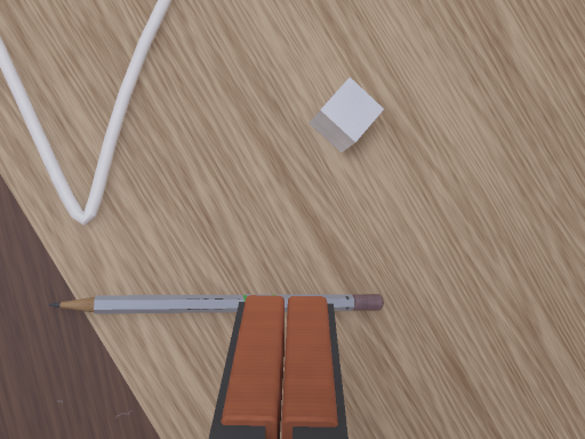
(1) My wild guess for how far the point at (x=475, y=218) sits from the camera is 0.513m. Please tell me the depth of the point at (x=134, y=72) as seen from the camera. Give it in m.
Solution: 0.244m
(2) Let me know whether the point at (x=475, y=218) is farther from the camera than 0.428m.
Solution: no
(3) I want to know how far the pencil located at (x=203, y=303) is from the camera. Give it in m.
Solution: 0.238m
